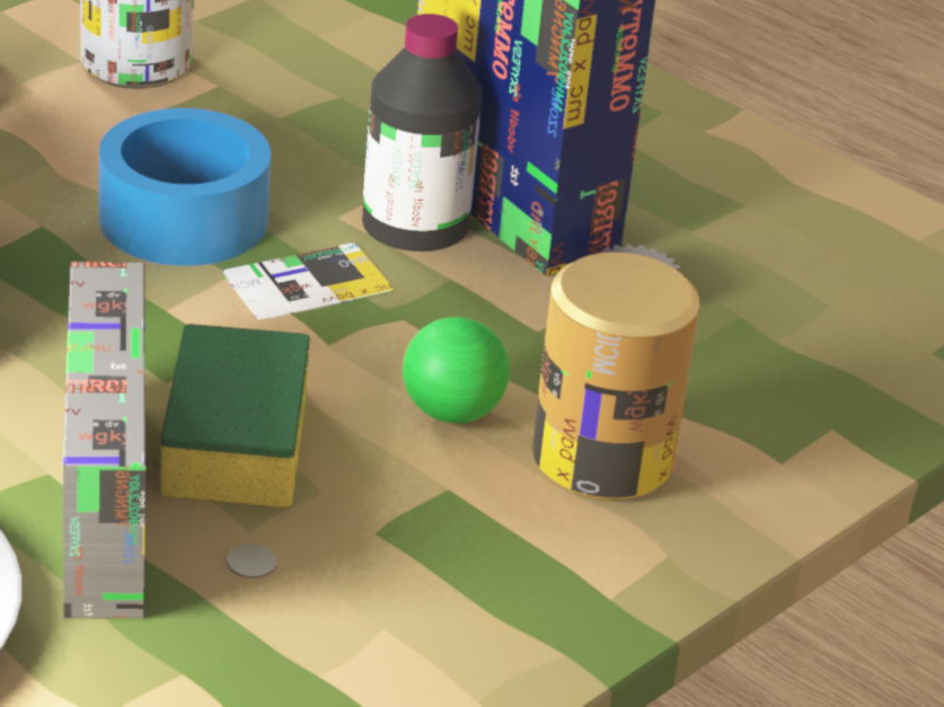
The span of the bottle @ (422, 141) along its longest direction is 0.5 ft.
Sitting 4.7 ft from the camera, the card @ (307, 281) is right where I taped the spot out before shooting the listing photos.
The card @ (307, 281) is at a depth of 4.7 ft.
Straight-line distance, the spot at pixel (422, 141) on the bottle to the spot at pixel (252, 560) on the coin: 1 ft.
